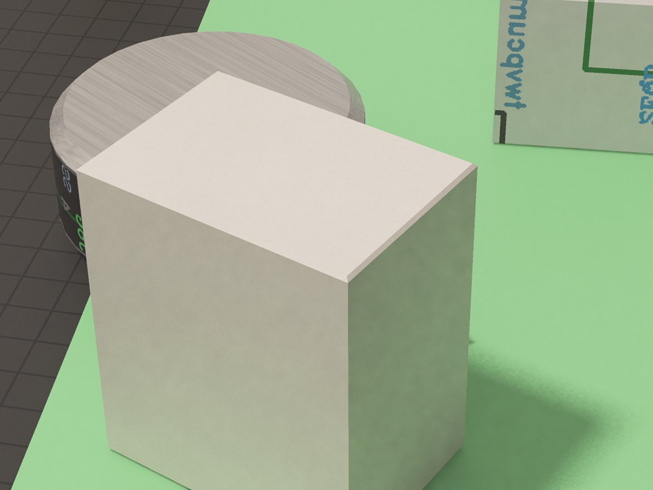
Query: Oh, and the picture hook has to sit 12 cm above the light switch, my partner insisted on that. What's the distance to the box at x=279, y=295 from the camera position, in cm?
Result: 34.6
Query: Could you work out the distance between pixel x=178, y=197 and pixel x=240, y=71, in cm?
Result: 13.3
